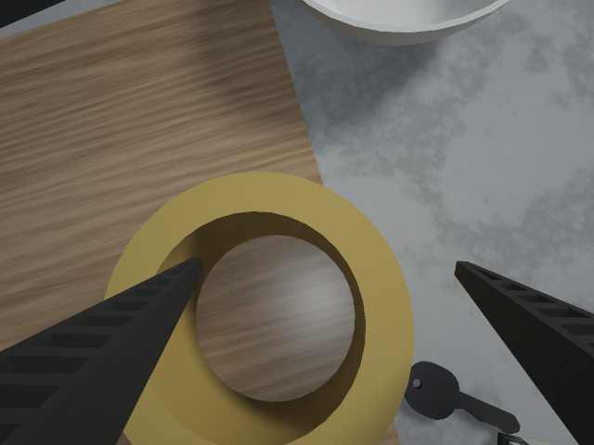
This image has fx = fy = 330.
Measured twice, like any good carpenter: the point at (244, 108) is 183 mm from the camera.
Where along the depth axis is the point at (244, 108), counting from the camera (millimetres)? 183 mm
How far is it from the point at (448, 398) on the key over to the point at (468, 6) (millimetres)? Approx. 190 mm
